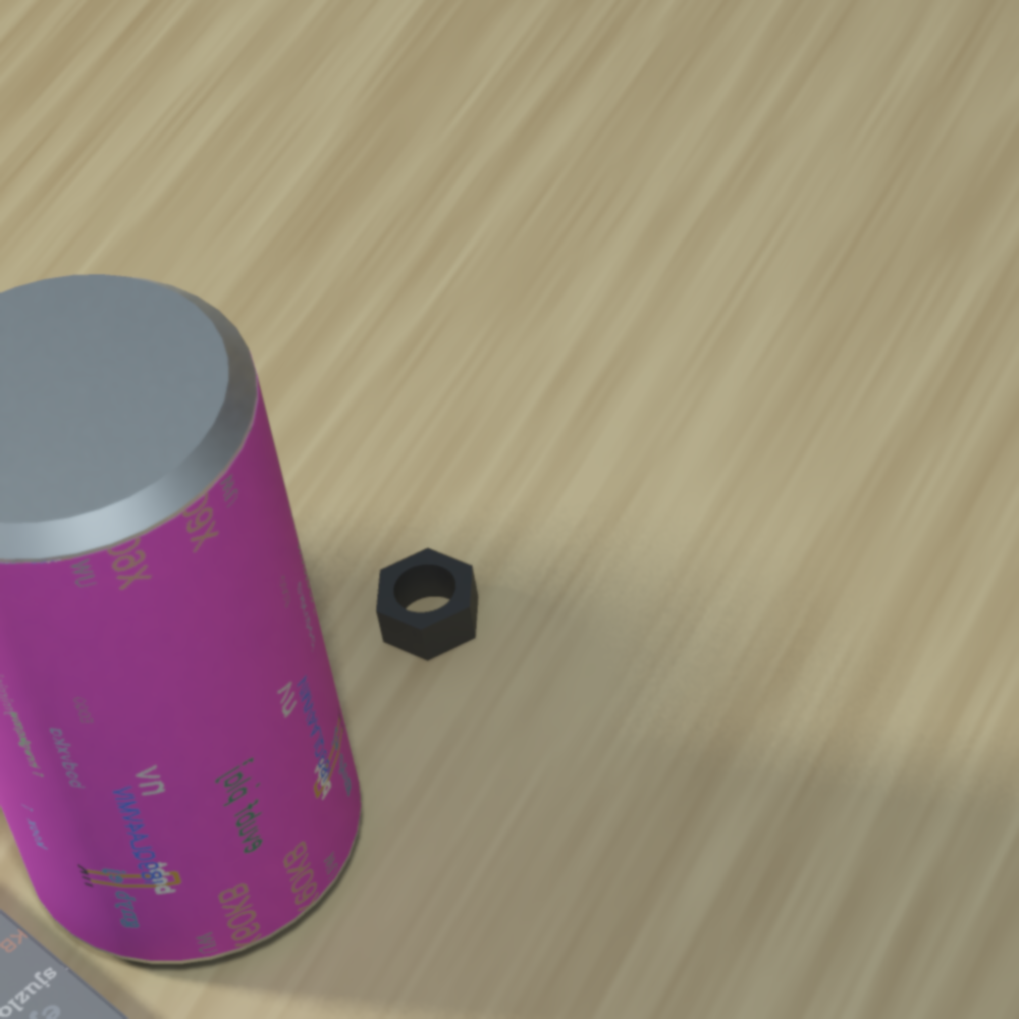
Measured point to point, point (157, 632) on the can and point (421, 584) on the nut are 13 cm apart.
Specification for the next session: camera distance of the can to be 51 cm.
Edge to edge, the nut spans 2 cm.
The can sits 49 cm from the camera.
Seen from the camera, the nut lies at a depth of 61 cm.
